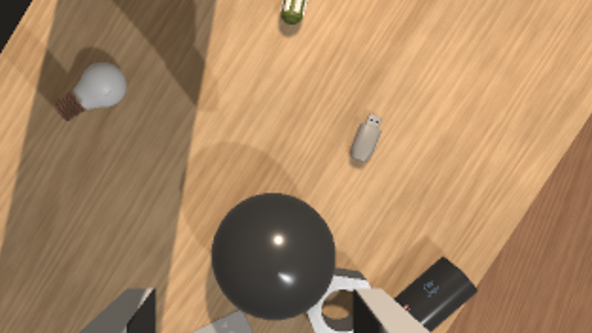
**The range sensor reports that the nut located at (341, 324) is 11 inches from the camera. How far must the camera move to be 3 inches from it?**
That would be 8 inches.

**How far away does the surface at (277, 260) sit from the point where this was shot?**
8.5 inches from the camera.

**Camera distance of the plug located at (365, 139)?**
Depth: 10.9 inches.

